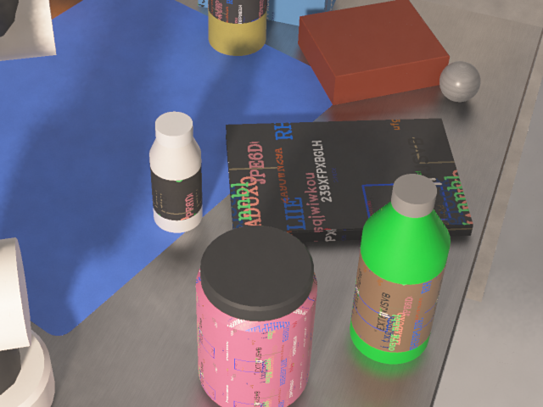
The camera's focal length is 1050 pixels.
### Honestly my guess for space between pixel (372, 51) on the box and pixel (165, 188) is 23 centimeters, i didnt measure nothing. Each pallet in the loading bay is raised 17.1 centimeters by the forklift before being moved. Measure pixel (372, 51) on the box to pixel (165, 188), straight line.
28.4 centimeters

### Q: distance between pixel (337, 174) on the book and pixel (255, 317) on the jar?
27.6 centimeters

